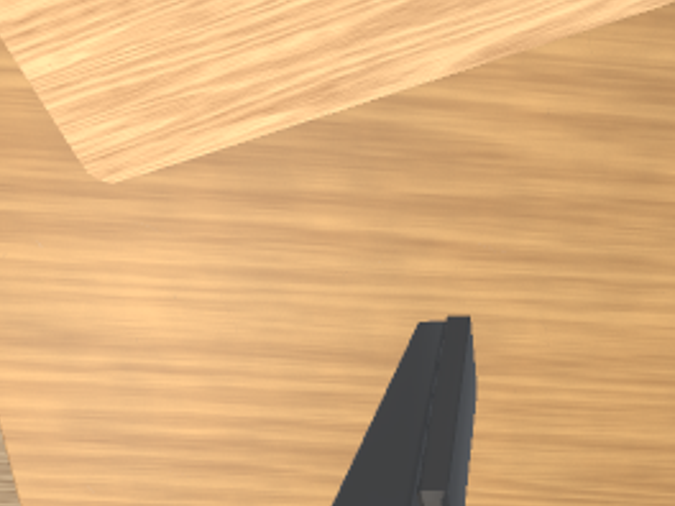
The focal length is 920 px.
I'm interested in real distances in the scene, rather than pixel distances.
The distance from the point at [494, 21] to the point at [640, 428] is 243 mm.
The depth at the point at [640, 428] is 489 mm.
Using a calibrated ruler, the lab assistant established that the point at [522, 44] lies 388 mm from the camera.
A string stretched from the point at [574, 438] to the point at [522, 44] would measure 228 mm.
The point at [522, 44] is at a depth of 388 mm.
